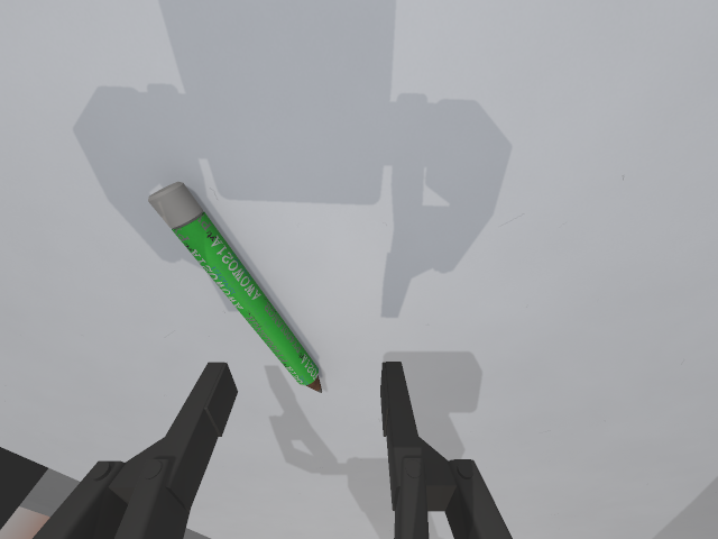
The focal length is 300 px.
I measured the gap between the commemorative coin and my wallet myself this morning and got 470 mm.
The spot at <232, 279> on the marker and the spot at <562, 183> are 125 mm apart.
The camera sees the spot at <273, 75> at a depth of 87 mm.
